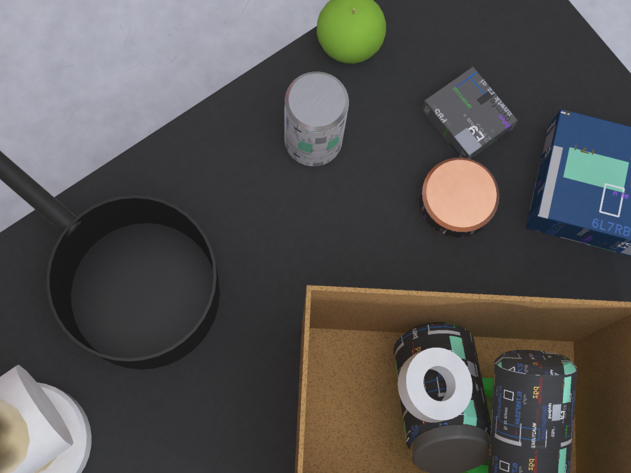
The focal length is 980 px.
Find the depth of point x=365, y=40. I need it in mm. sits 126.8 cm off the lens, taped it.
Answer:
1268 millimetres
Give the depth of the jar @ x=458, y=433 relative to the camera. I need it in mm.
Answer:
About 1043 millimetres
